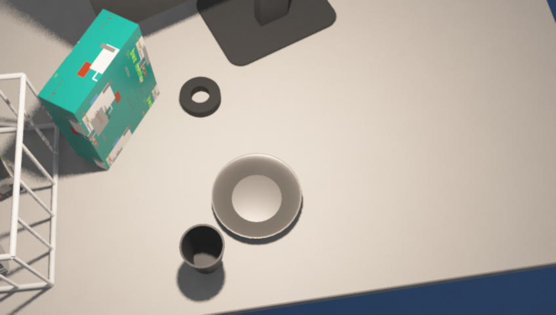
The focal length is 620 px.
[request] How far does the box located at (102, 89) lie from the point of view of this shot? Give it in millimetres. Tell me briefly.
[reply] About 875 mm from the camera.
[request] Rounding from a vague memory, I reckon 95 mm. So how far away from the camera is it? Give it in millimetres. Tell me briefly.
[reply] 875 mm, roughly.
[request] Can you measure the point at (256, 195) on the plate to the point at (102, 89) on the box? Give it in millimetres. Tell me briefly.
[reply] 291 mm
